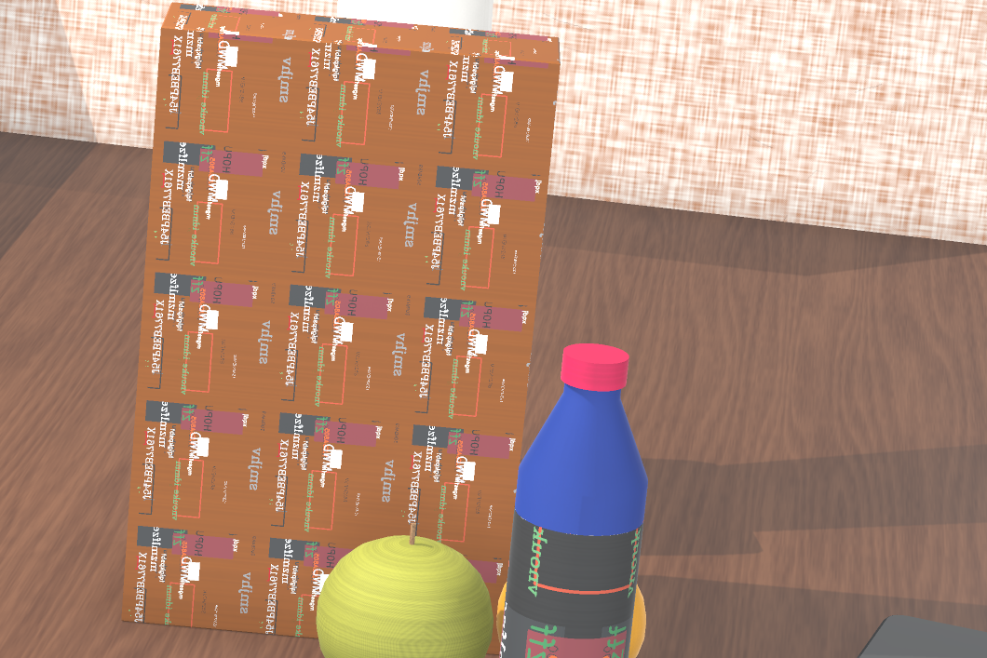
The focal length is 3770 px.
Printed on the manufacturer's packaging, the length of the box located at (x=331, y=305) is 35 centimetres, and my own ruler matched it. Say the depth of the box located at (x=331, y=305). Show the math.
Real size ≈ 35.0 cm (as stated)
Opposite edges: (306, 637), (363, 19)
Size in pixels = √((363 - 306)² + (637 - 19)²) = 621 px
Distance = focal length · real size / size in pixels = 3770 · 35.0 / 621 = 212.5 cm
